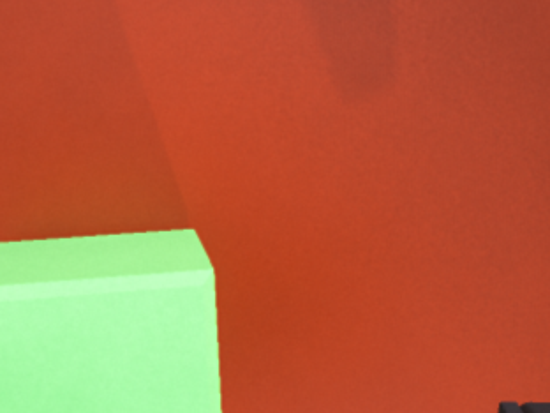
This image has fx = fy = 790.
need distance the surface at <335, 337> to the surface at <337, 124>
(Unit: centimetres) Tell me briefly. About 3.3 cm.
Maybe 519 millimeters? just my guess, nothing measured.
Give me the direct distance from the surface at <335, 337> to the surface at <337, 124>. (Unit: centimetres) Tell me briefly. Estimated: 3.3 cm.
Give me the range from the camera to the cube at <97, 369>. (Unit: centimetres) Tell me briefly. 8.8 cm from the camera.
